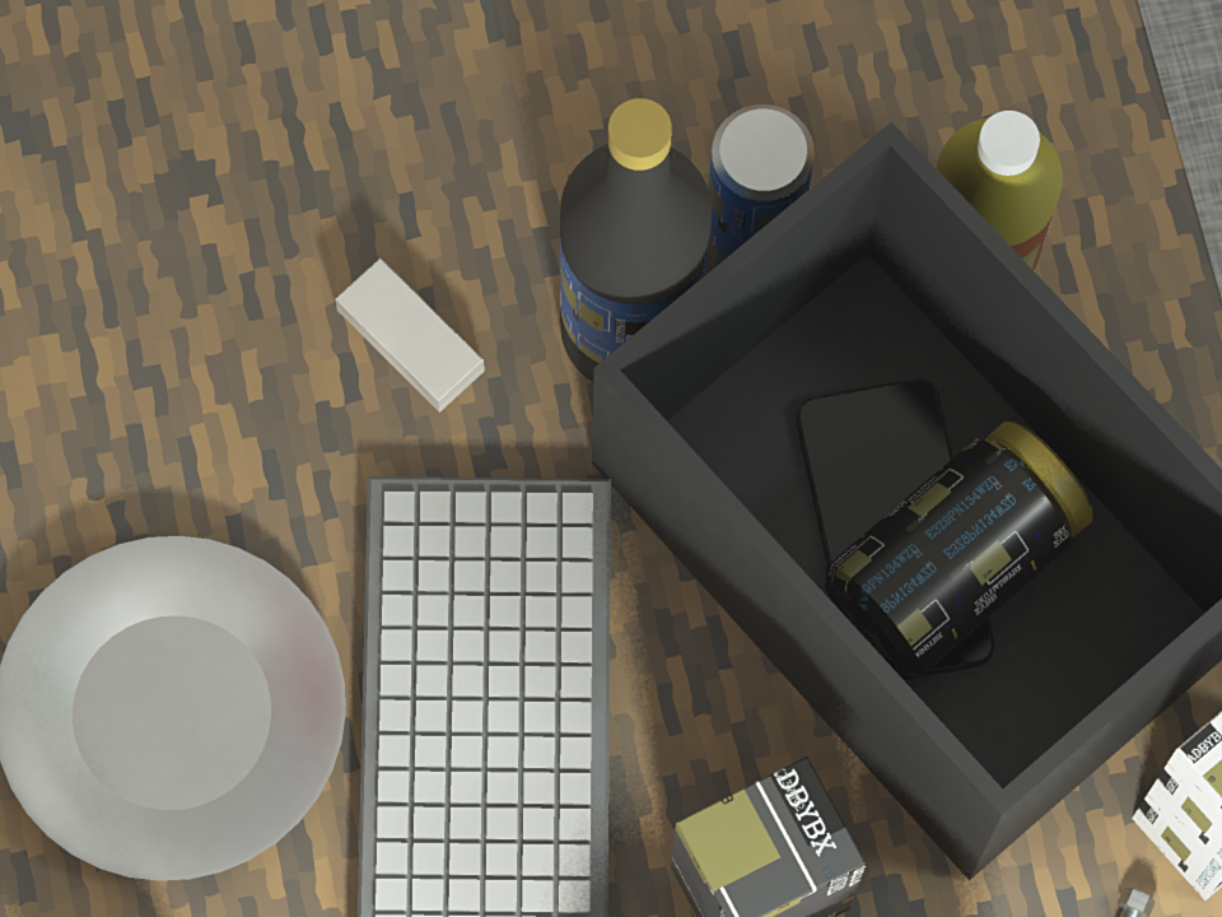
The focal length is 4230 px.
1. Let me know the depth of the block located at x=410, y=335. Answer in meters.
2.27 metres
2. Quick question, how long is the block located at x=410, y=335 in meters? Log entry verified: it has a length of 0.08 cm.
0.08 cm can't be right. It looks like about 0.08 metres.
